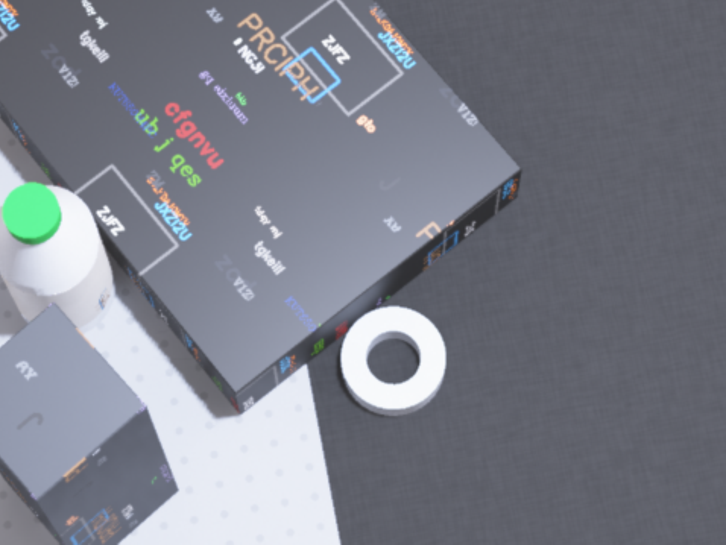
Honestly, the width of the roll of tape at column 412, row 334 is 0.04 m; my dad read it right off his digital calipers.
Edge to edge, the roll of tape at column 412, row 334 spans 0.04 m.
